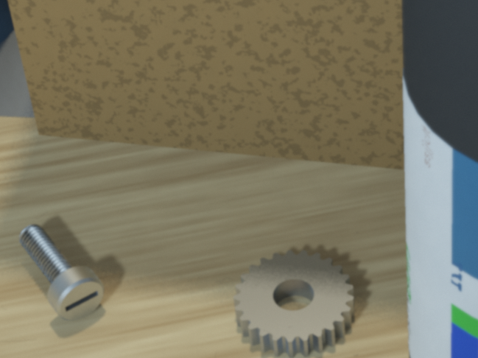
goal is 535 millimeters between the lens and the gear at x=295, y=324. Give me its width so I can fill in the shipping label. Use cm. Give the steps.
Distance from the camera ≈ 60.6 cm
Endpoints: (234, 307), (354, 300)
Apparent size = sqrt((354 - 234)^2 + (307 - 300)^2) = 120 px
Focal length ≈ 1770 px
True size = distance from the camera * apparent size / focal length = 60.6 * 120 / 1770 = 4.1 cm
